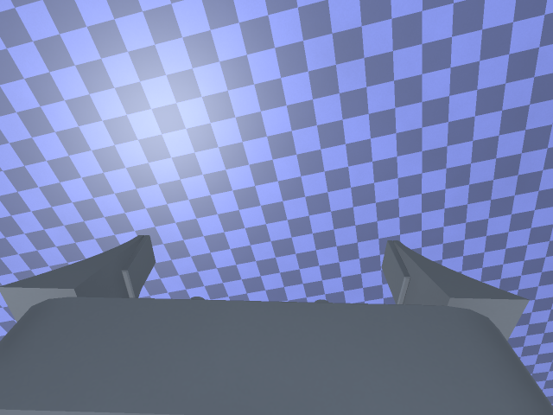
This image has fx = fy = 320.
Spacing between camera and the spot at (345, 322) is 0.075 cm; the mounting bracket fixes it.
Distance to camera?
About 0.075 metres, going by the photo. Is 0.075 cm a typo?
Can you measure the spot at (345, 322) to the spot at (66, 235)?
0.22 metres
